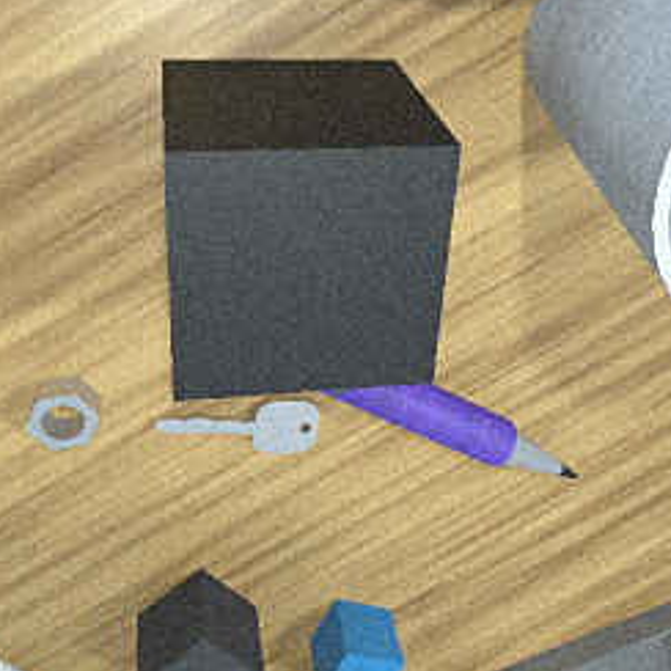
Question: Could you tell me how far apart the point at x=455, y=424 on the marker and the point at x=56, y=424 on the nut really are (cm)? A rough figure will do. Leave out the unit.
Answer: 13

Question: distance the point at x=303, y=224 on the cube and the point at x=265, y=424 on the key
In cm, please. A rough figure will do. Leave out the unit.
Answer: 12

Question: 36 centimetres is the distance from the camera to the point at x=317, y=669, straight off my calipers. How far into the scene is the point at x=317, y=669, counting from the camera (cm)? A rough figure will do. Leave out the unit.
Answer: 36

